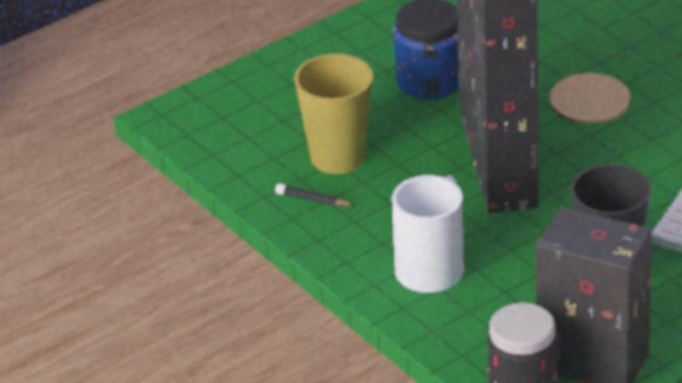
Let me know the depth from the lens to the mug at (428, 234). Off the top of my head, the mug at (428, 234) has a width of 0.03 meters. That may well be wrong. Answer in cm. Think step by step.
Physical size: about 6.8 cm
Edge pixels: (396, 235), (461, 233)
Size in the image = sqrt((461 - 396)^2 + (235 - 233)^2) = 65 px
Focal length: about 3140 px
Depth = focal length * physical size / size in the image = 3140 * 6.8 / 65 = 328.5 cm
